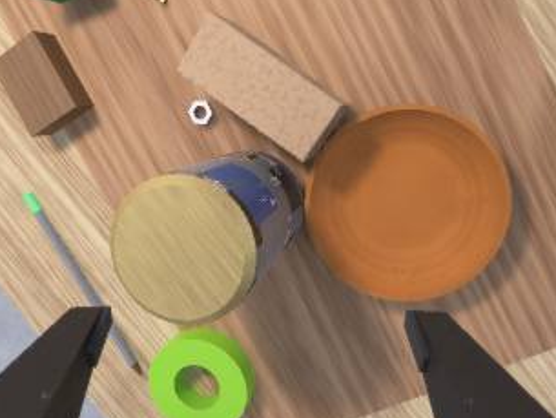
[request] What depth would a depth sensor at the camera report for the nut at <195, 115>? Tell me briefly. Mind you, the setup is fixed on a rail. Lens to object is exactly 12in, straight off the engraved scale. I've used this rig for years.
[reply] Along the camera's viewing axis, the nut at <195, 115> is 12in out.
